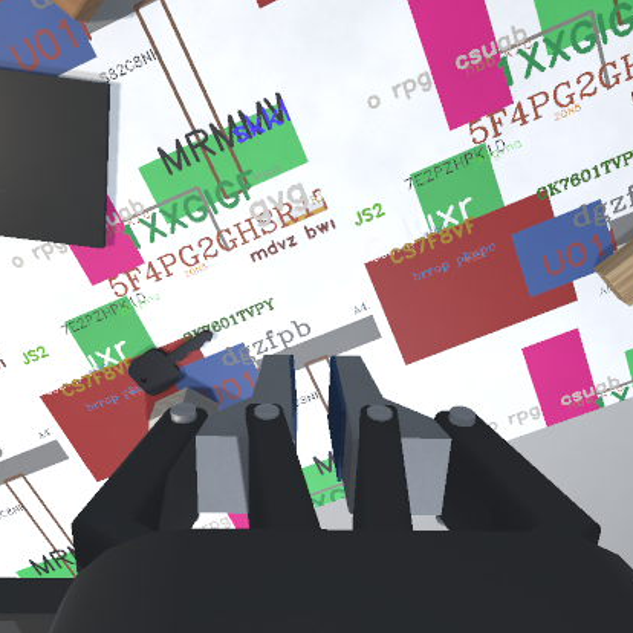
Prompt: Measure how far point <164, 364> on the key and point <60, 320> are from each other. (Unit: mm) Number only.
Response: 64

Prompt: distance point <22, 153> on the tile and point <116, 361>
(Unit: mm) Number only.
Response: 126

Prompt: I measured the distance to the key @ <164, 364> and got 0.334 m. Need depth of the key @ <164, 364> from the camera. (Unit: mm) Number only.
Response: 334

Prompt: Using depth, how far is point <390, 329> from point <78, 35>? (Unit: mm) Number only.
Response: 224

